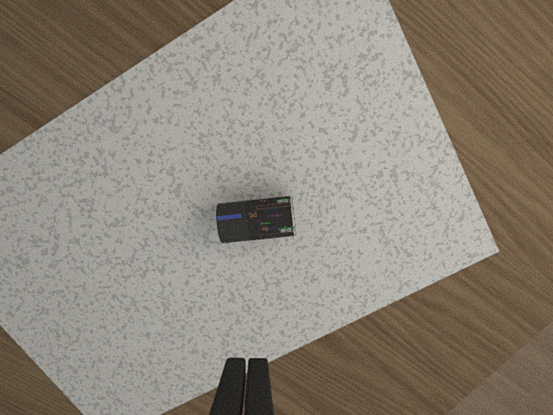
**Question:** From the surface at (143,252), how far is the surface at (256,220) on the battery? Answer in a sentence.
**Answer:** The direct distance between the surface at (256,220) on the battery and the surface at (143,252) works out to 11.5 cm.

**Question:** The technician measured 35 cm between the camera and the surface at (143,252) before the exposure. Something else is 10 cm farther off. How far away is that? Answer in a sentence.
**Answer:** It works out to 45 cm.

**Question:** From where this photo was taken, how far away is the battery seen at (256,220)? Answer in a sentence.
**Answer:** The camera sees the battery seen at (256,220) at a depth of 30.6 cm.

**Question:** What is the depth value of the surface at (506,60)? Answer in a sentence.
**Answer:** Measured from the camera, the surface at (506,60) is 30.1 cm away.

